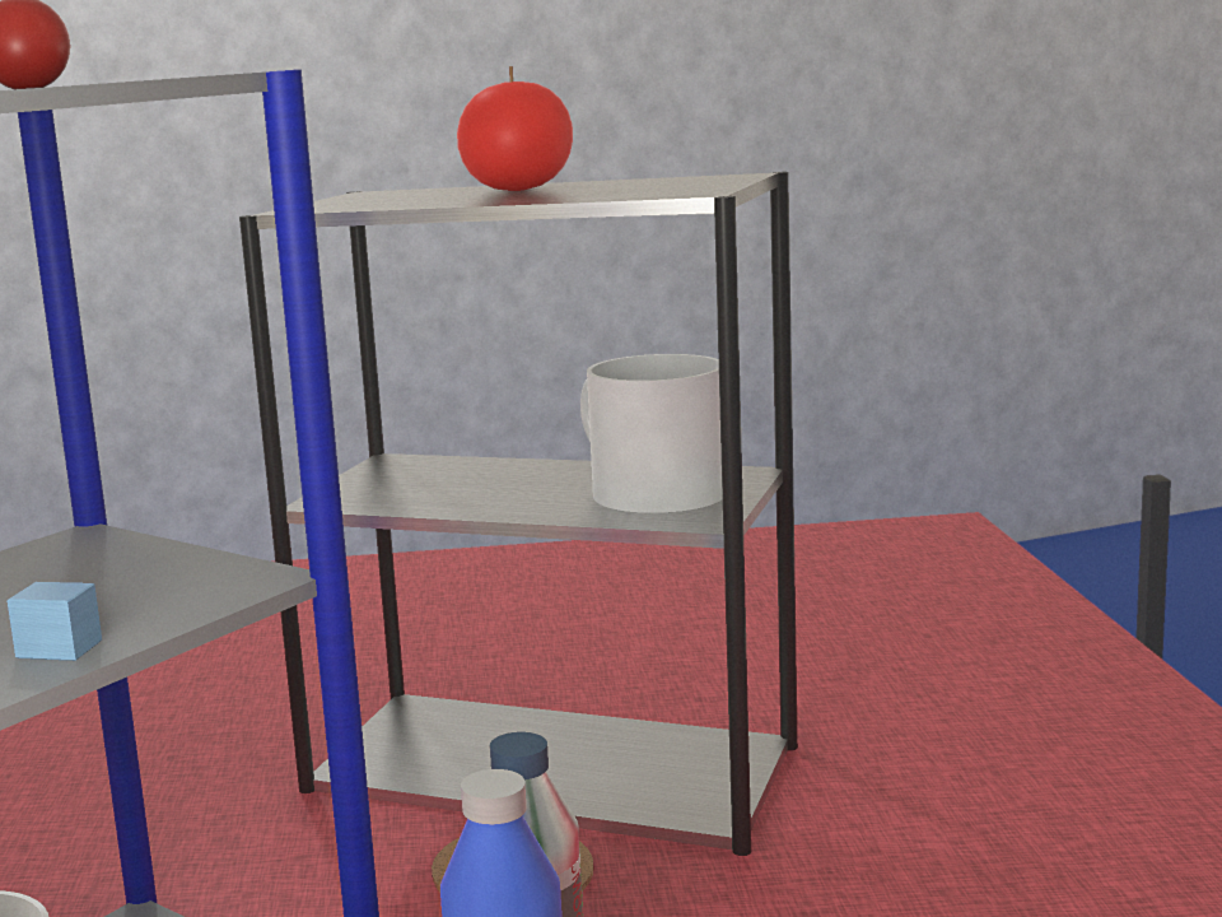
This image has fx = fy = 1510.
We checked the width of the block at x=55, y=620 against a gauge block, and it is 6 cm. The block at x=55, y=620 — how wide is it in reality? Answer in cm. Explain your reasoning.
Actual size ≈ 6.0 cm (your figure)
No estimate is needed, so the answer is 6.0 cm.
